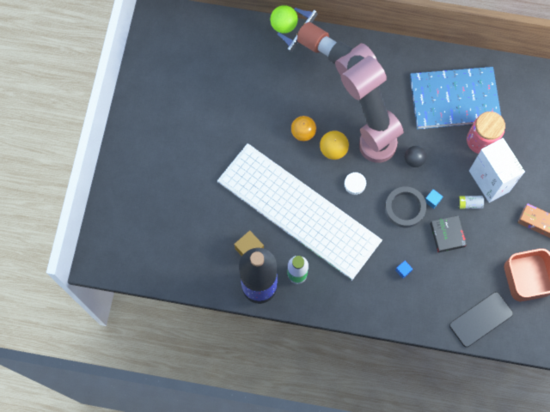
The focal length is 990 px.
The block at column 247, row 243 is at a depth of 8.2 ft.
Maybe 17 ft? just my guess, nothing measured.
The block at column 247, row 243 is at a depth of 8.2 ft.
